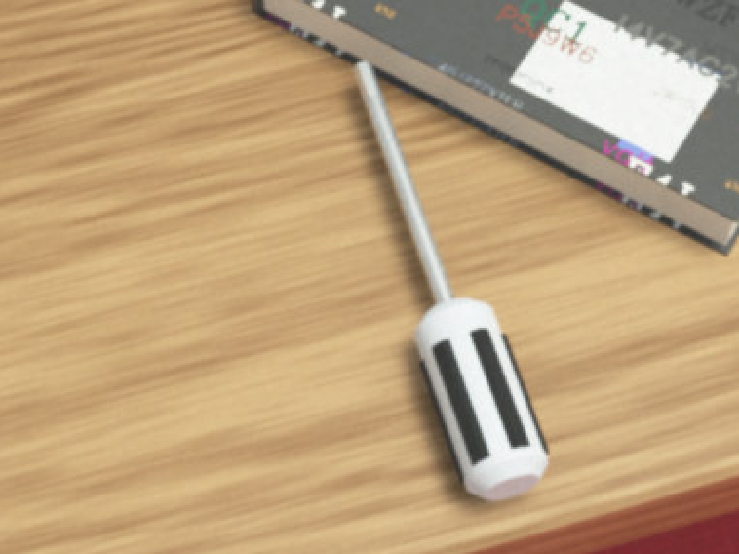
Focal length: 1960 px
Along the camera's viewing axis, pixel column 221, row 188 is 473 mm out.
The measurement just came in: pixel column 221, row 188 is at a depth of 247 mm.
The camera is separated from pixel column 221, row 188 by 247 mm.
